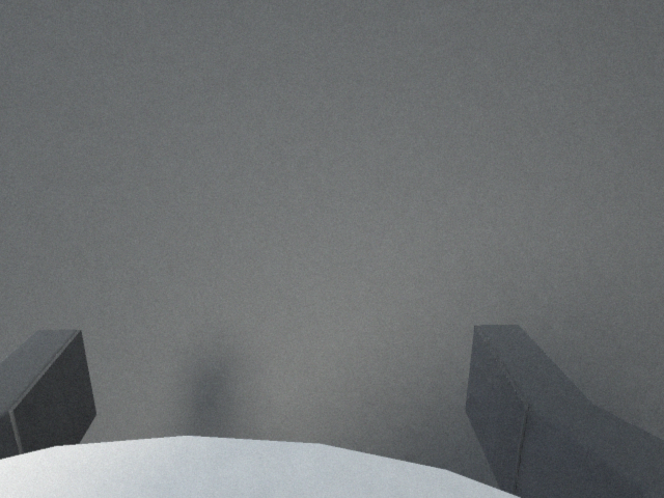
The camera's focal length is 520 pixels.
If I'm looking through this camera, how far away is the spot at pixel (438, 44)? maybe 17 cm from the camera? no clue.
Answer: approx. 18.9 cm
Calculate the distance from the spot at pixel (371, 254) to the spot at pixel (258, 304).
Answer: approx. 4 cm
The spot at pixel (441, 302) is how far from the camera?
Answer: approx. 15.7 cm
